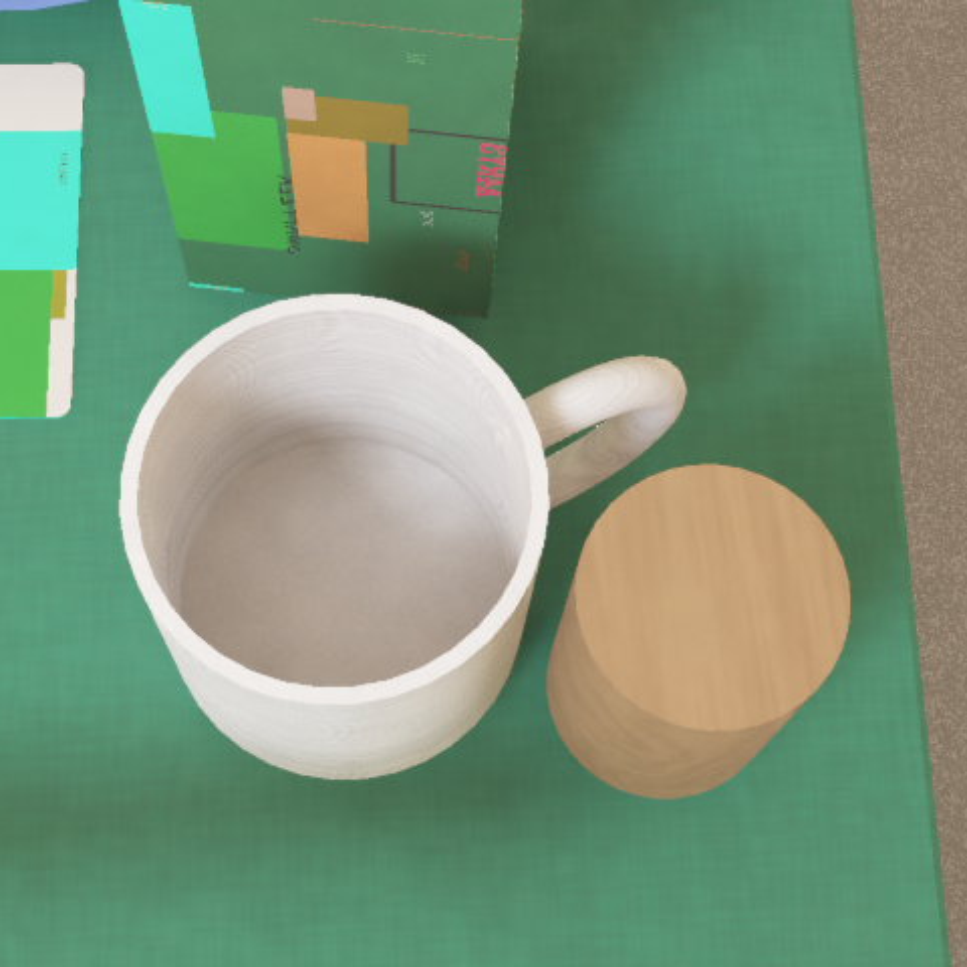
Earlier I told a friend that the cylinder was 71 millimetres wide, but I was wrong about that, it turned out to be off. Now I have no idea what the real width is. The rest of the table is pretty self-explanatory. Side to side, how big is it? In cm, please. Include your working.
Depth ≈ 36.7 cm
Opposite edges: (588, 534), (786, 720)
Size in pixels = sqrt((786 - 588)^2 + (720 - 534)^2) = 272 px
Focal length ≈ 2100 px
True size = depth * size in pixels / focal length = 36.7 * 272 / 2100 = 4.8 cm
